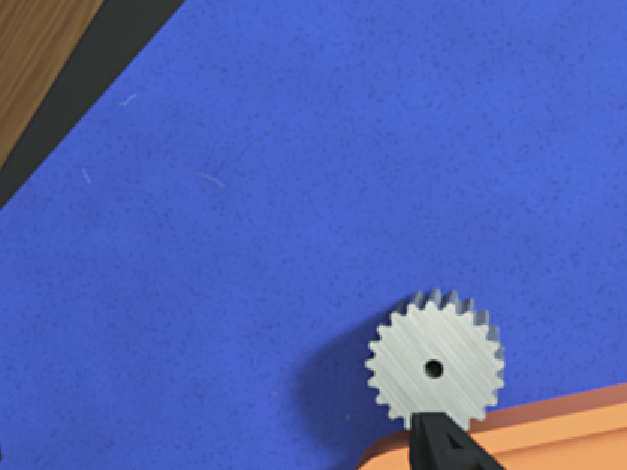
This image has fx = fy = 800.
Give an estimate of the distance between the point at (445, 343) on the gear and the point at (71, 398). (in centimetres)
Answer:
14.3
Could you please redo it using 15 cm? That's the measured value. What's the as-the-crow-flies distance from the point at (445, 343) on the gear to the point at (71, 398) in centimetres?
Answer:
15
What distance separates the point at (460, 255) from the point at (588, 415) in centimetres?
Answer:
6.4
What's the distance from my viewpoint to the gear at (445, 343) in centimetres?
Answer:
25.2
